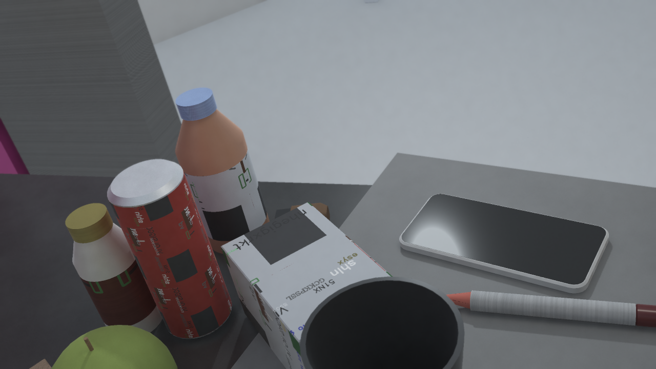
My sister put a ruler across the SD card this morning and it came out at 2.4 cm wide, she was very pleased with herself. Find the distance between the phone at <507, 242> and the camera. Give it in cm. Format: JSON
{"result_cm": 53.2}
